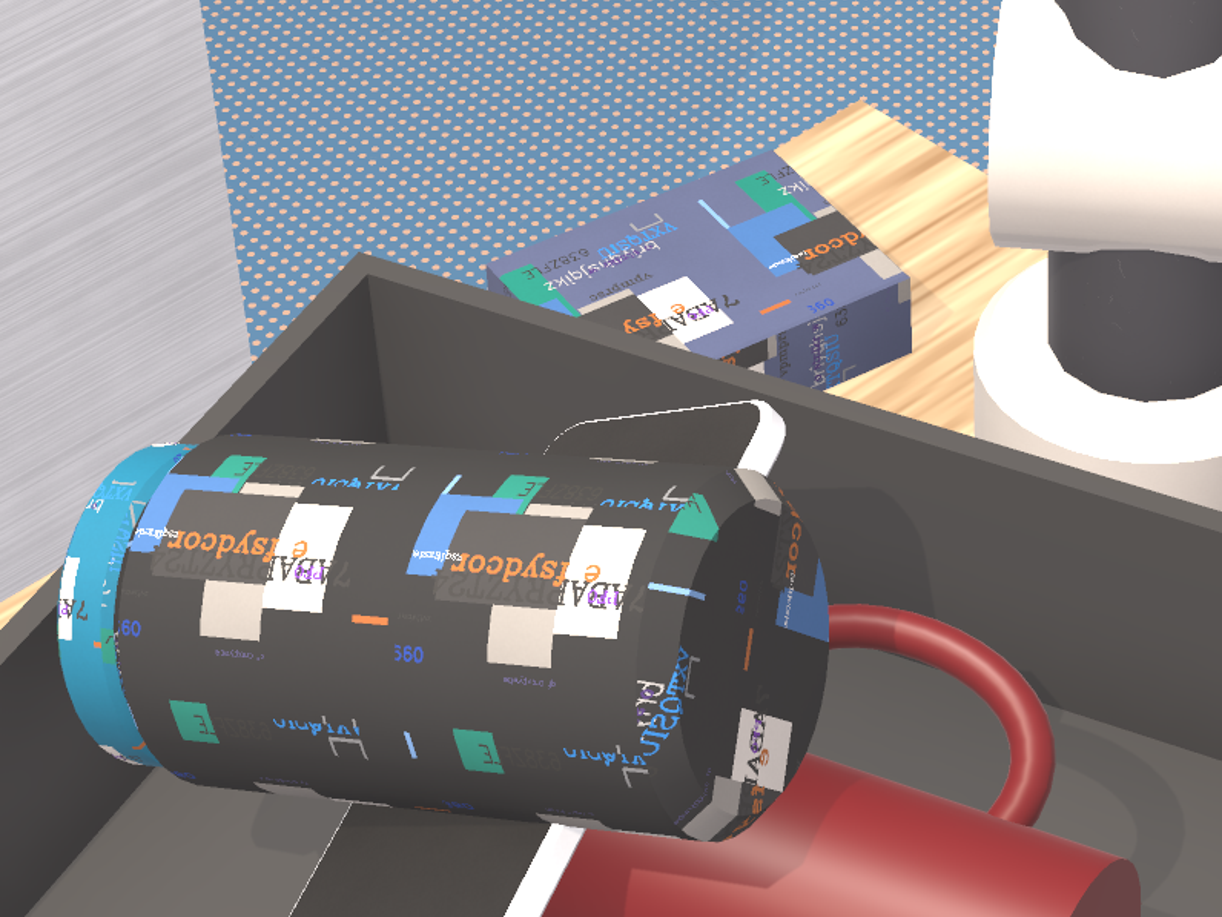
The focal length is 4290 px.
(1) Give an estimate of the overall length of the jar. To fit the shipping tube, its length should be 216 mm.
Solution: 165 mm.
